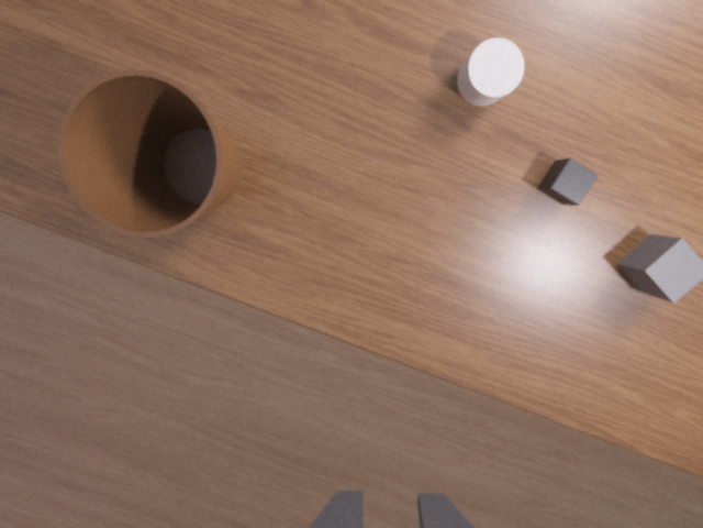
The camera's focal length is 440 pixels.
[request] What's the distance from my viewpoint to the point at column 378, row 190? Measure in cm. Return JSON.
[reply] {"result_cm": 33}
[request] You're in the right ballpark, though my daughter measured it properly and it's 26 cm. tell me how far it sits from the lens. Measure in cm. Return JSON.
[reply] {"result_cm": 26}
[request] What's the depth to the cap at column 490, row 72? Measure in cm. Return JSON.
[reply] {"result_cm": 23}
